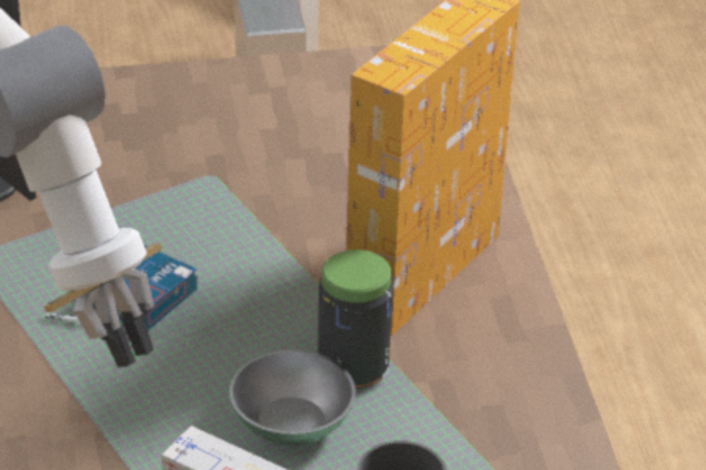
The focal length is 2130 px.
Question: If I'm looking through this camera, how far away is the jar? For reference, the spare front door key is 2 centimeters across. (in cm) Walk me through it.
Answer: Physical size ≈ 6.7 cm
Endpoints: (319, 317), (391, 320)
Size in the image = √((391 − 319)² + (320 − 317)²) = 72 px
Distance = focal length × physical size ÷ size in the image = 2130 × 6.7 ÷ 72 = 198.2 cm
